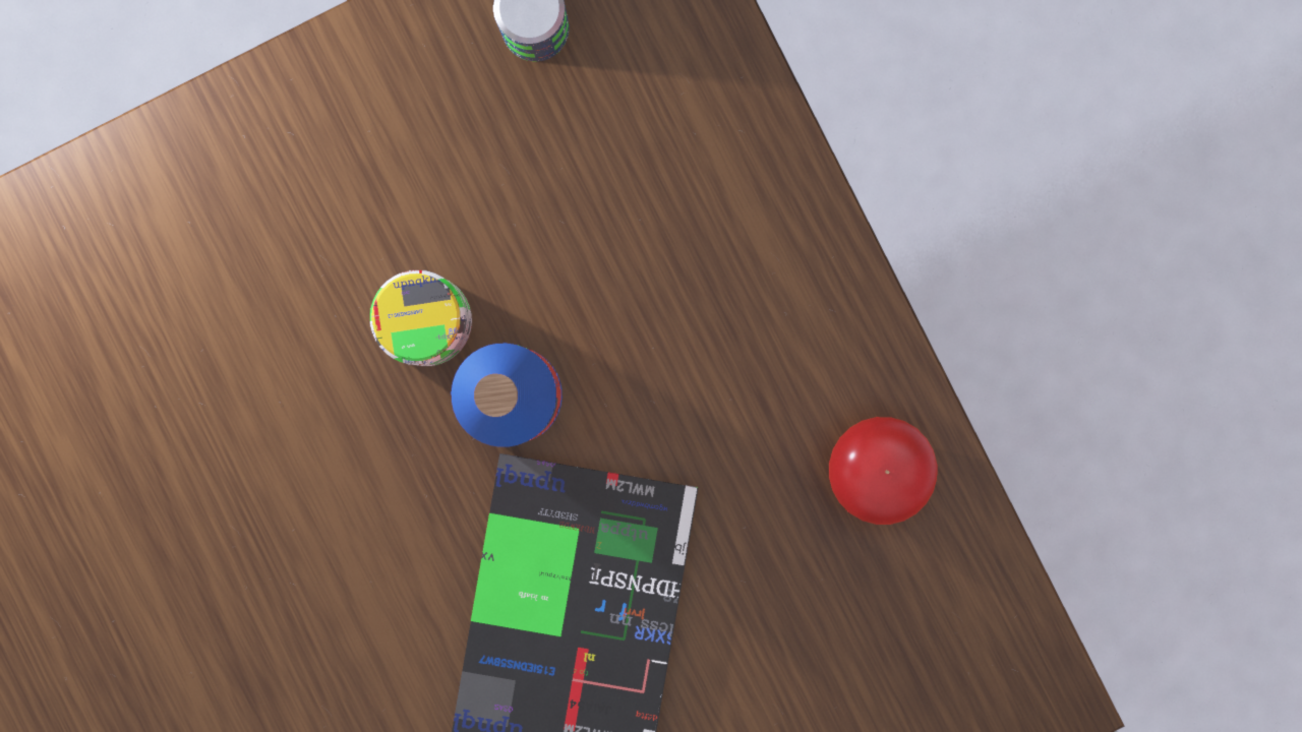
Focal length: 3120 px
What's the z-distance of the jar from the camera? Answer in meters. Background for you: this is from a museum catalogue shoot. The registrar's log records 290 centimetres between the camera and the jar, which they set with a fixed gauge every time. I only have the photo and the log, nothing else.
2.9m
